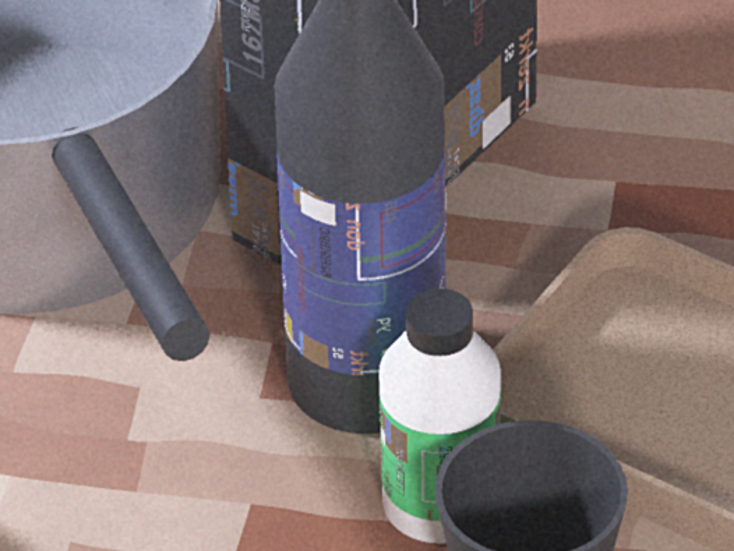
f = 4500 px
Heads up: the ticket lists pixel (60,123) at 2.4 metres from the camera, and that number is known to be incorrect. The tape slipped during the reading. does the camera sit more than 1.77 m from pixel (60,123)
Yes
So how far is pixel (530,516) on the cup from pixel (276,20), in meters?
0.26
